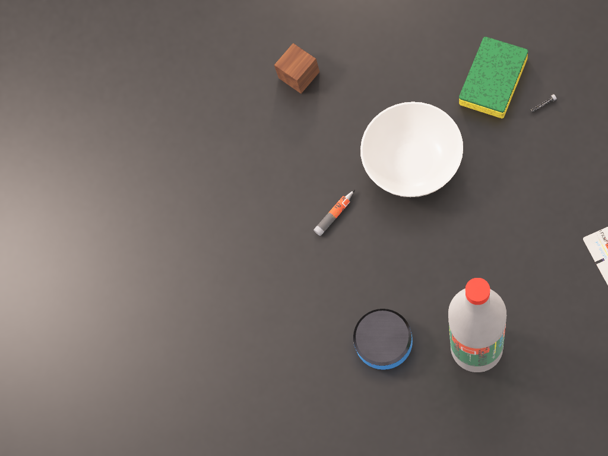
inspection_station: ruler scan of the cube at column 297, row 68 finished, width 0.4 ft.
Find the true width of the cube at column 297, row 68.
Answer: 0.4 ft.
